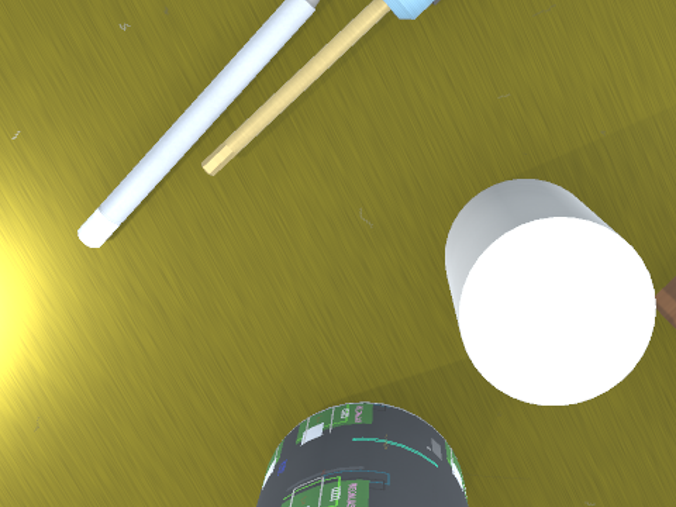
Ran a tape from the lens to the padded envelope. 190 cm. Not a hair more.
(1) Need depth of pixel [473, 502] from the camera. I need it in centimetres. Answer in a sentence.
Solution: The z-distance from the camera to pixel [473, 502] is 30.1 cm.
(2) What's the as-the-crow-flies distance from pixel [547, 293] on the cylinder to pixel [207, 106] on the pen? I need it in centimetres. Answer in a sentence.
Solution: As the crow flies, pixel [547, 293] on the cylinder to pixel [207, 106] on the pen is 11.4 cm.
